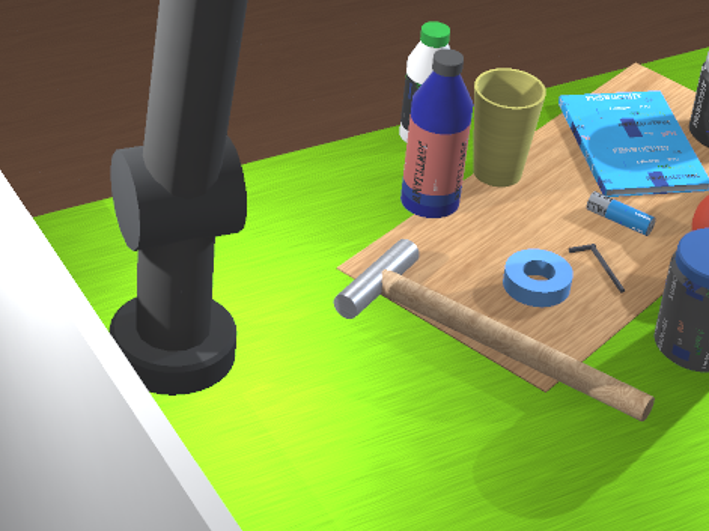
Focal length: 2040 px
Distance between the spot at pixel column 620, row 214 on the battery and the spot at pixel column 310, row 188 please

32 centimetres

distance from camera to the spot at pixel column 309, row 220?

205 centimetres

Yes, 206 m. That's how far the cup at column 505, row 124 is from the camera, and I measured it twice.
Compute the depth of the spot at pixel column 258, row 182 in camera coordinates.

209 centimetres

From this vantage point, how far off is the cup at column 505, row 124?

About 206 centimetres, going by the photo. Is 206 m a typo?

